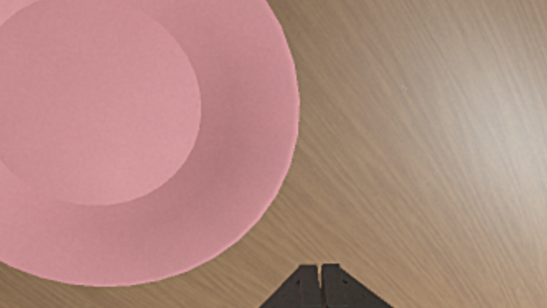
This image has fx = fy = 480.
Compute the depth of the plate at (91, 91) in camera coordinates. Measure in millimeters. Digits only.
203
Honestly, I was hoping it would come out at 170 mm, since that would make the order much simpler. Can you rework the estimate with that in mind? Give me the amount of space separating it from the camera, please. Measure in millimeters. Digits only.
203
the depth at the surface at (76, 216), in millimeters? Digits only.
235
